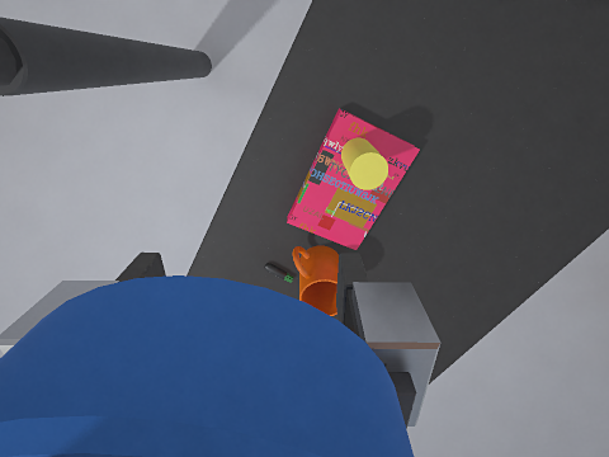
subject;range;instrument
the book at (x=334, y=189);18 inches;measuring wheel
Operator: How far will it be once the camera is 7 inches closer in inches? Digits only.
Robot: 11
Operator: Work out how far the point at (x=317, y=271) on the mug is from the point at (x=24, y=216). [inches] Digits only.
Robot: 68
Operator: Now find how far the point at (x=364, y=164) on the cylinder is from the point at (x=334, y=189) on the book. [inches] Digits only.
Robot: 4.2
